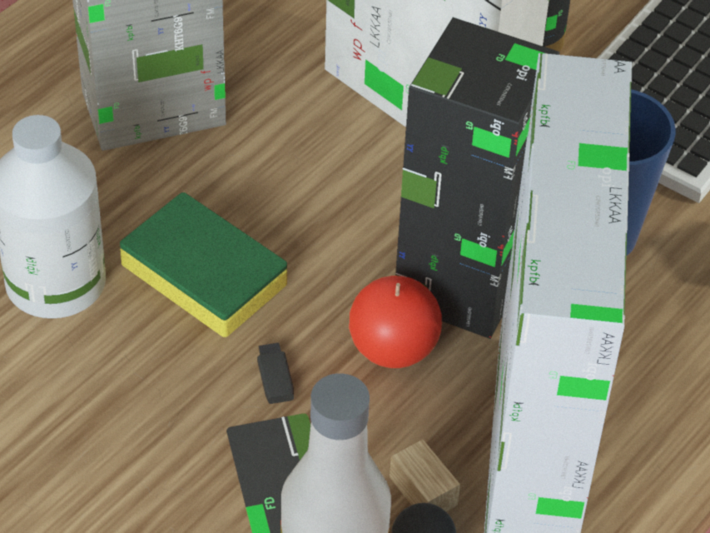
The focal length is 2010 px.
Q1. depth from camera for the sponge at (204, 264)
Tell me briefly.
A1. 1348 mm.

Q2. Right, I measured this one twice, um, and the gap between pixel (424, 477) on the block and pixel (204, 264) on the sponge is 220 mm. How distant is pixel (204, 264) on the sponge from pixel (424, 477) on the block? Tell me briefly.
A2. That's given as 220 mm.

